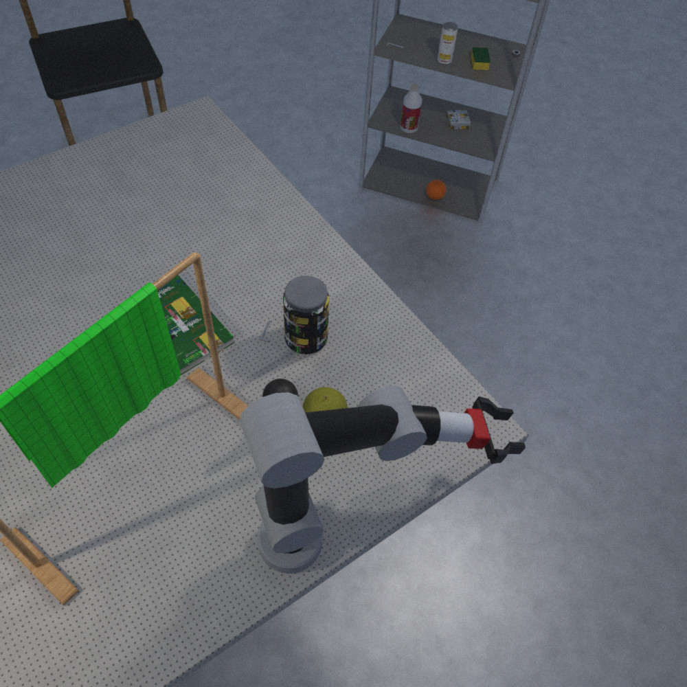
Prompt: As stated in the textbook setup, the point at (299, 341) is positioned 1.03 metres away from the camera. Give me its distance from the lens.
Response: 1.03 metres

